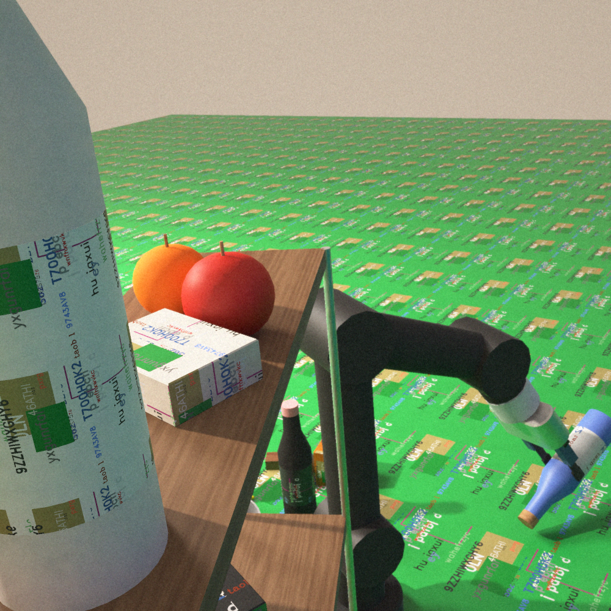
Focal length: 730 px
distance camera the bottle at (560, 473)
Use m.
1.214
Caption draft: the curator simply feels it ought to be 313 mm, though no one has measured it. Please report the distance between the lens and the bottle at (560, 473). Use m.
1.214
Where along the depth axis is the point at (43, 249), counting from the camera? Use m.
0.238
